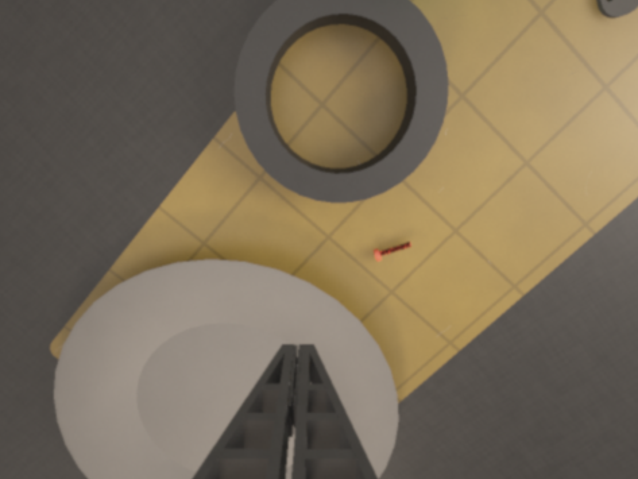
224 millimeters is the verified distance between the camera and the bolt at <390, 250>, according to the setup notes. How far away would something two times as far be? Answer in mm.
448 millimeters

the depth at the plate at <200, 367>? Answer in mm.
248 millimeters

